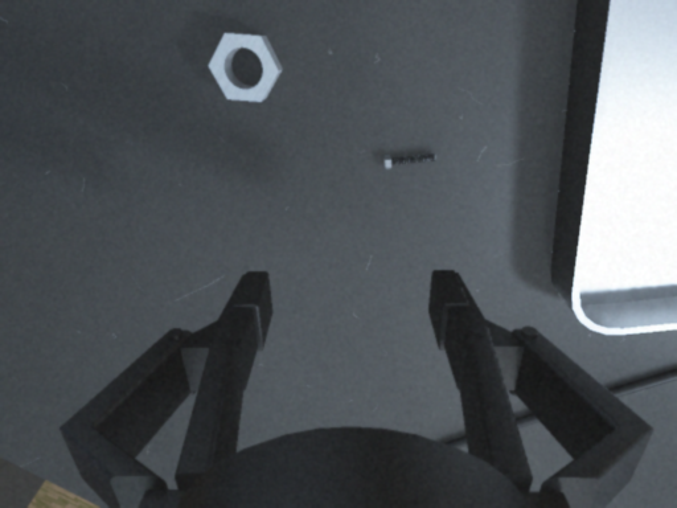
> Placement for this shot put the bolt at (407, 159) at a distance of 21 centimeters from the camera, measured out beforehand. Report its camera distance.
21 centimeters
